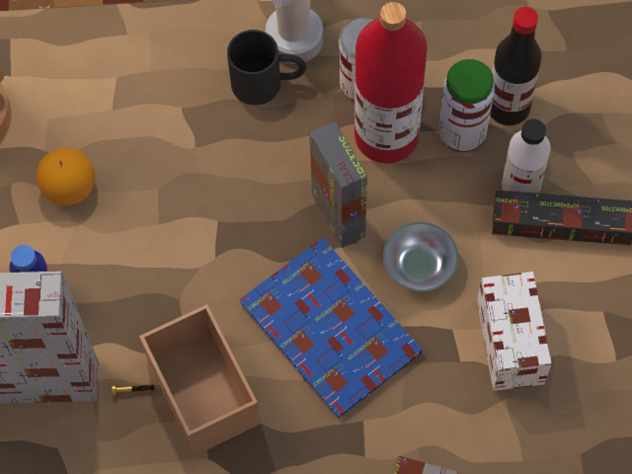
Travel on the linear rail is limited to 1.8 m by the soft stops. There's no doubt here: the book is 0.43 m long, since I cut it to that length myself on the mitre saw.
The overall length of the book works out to 0.43 m.
